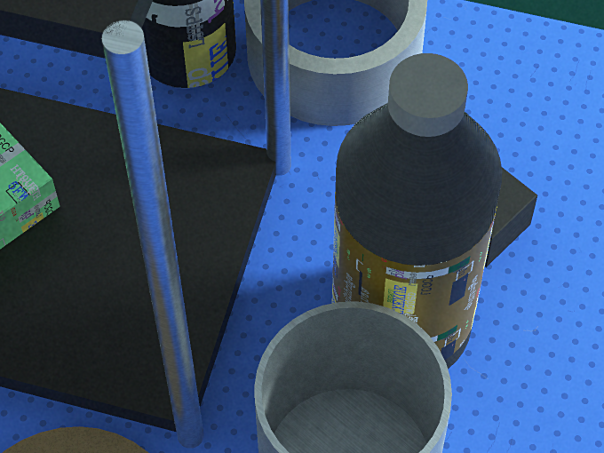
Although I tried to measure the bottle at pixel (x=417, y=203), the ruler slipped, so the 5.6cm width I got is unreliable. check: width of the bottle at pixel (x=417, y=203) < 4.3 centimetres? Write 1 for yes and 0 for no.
0
